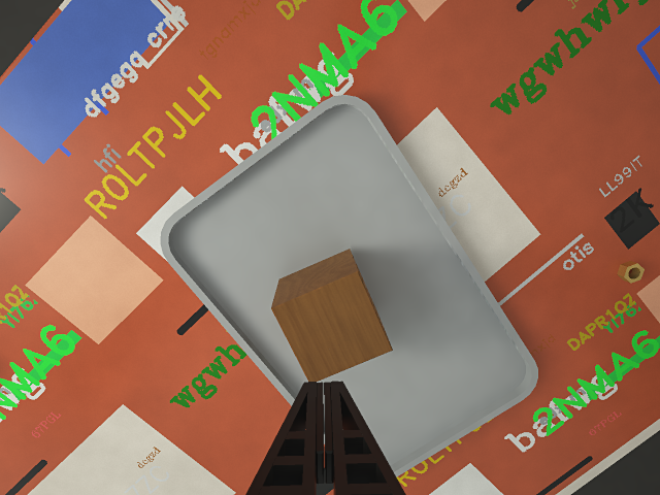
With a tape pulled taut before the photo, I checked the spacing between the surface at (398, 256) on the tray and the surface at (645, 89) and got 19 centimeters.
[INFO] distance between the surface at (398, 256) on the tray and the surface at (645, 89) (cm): 19
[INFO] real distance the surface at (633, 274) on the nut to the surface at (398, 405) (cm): 19
